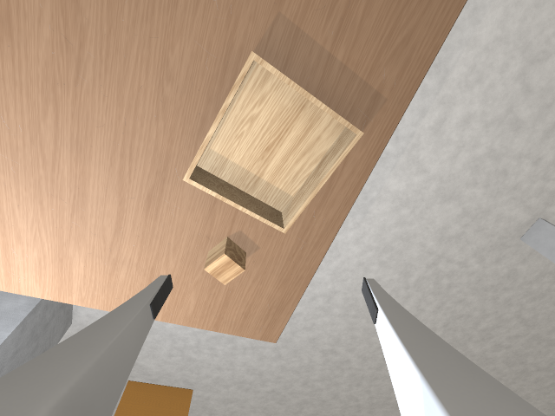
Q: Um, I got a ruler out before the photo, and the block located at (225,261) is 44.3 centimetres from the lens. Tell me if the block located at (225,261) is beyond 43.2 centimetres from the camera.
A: yep
